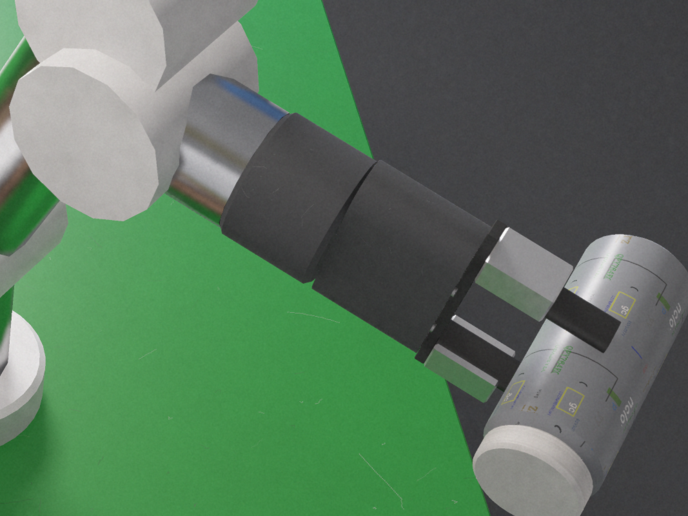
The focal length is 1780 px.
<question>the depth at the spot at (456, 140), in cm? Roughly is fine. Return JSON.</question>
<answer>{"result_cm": 254}</answer>
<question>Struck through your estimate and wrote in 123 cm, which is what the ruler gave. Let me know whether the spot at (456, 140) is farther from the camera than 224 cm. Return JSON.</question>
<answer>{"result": false}</answer>
